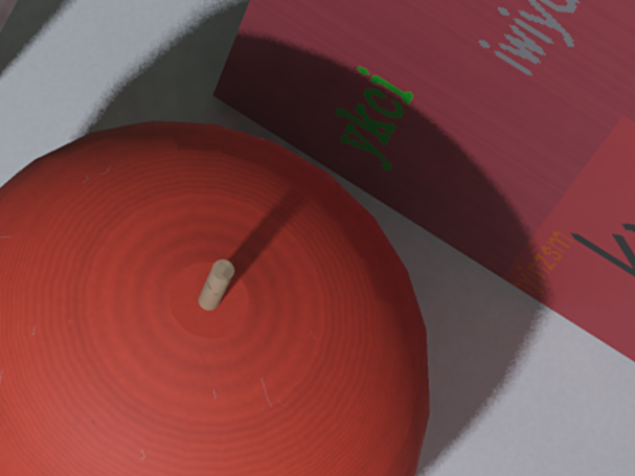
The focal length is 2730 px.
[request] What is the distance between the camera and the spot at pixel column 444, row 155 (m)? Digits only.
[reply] 0.37
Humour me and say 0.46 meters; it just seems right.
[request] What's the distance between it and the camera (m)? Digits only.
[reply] 0.37
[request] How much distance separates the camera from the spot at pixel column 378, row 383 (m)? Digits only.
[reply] 0.325
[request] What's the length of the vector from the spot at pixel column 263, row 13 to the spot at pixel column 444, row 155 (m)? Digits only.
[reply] 0.031
